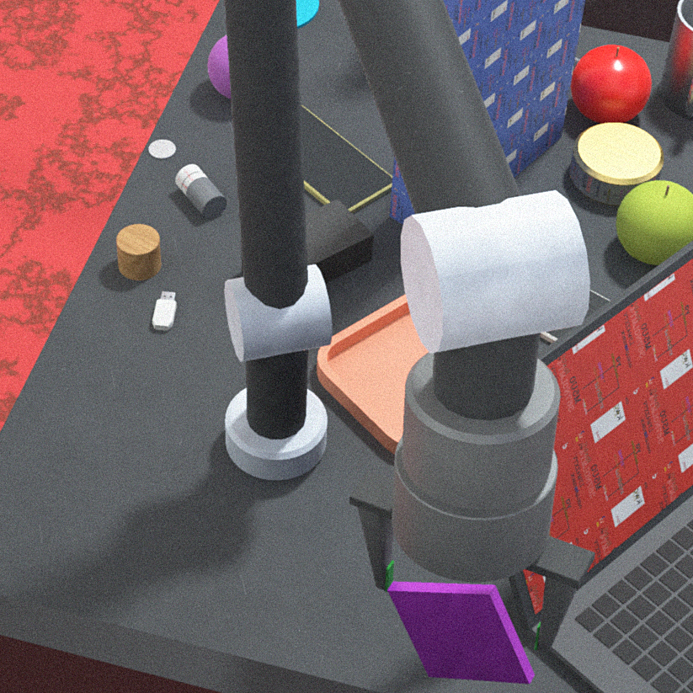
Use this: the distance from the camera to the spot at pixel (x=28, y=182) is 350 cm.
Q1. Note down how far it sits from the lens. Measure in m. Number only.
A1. 3.5

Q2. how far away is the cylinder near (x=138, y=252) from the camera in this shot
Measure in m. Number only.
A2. 1.992

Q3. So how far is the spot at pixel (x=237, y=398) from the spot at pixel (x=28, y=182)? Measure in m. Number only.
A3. 1.762

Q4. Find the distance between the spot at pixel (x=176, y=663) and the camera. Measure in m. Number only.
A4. 1.019

